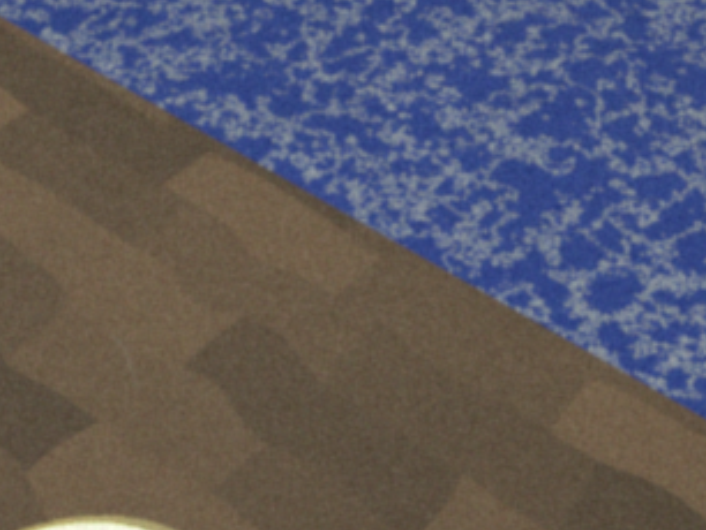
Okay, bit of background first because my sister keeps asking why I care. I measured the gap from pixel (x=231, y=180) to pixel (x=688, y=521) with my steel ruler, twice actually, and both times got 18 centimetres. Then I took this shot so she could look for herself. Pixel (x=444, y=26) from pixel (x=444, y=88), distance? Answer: 14.4 centimetres
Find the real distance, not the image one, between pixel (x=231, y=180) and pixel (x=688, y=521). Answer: 18 centimetres
